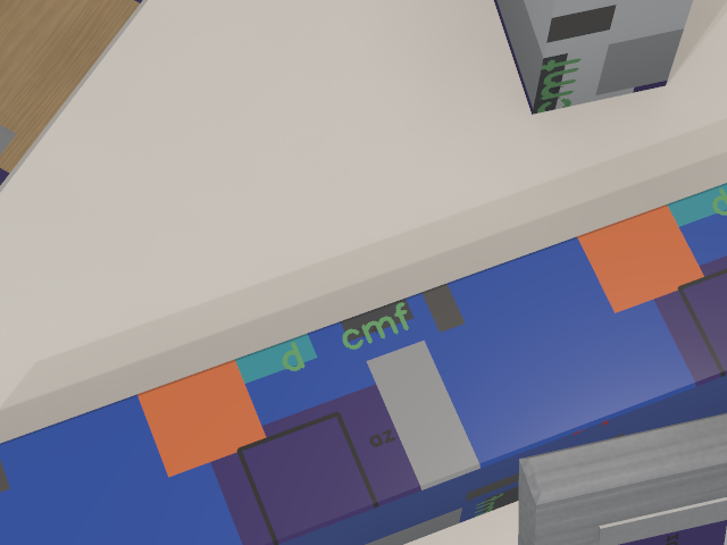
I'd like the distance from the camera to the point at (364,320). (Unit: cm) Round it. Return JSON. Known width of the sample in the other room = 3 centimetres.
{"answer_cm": 44}

